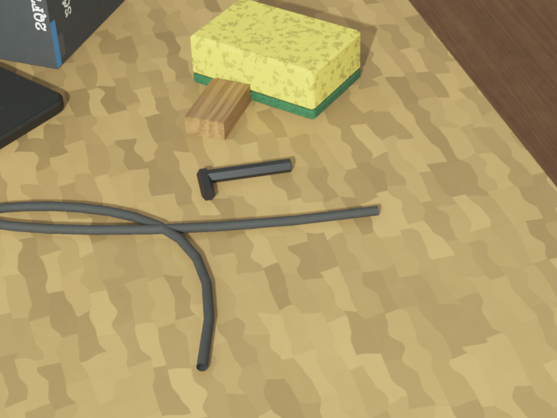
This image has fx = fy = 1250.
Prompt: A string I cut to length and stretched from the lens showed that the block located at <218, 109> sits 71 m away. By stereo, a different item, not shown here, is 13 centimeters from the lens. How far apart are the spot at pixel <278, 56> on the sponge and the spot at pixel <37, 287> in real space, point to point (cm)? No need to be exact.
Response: 20 centimeters.

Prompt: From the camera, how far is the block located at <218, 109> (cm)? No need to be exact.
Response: About 71 centimeters, going by the photo. Is 71 m a typo?

